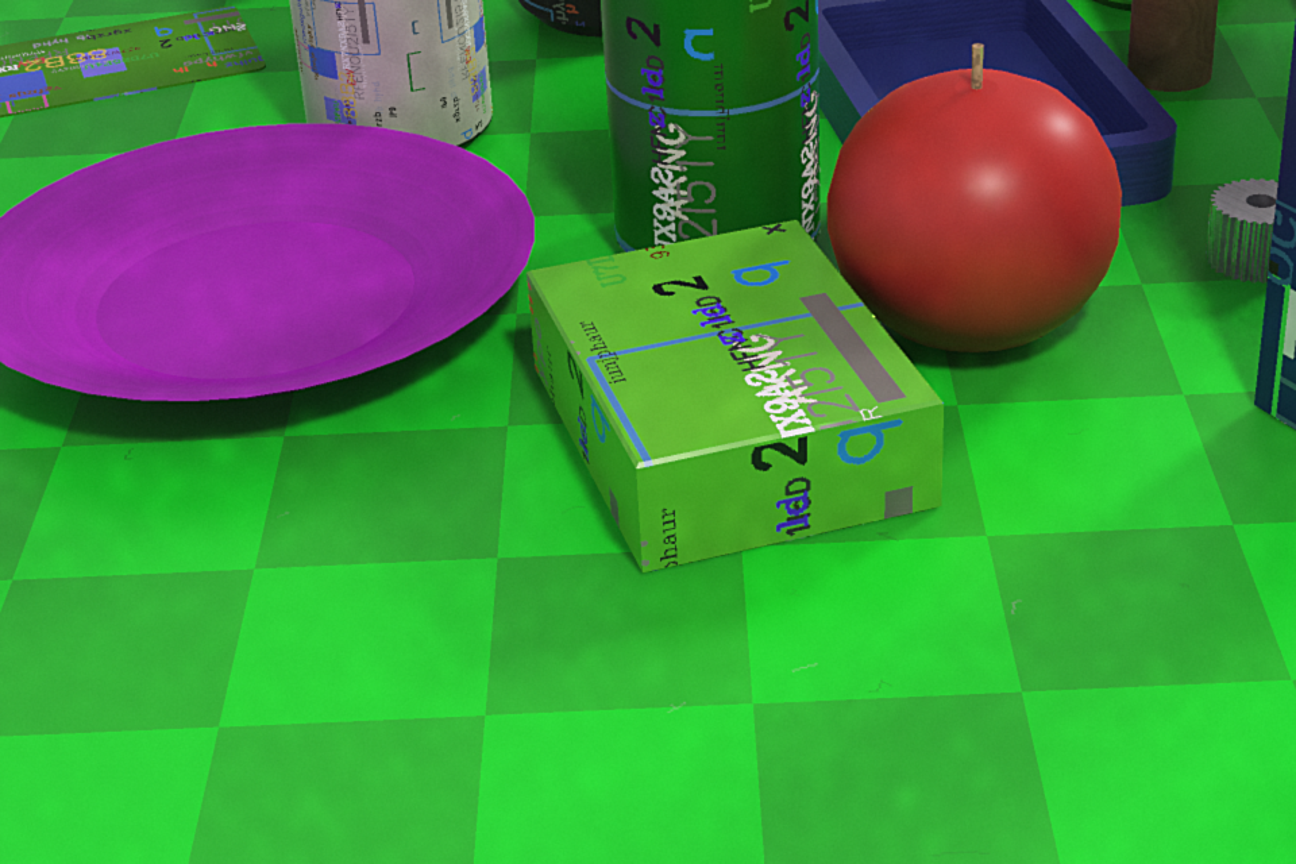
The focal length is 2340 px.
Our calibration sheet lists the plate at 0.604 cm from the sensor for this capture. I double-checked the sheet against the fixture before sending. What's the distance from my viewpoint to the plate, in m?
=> About 0.604 m, going by the photo. Is 0.604 cm a typo?
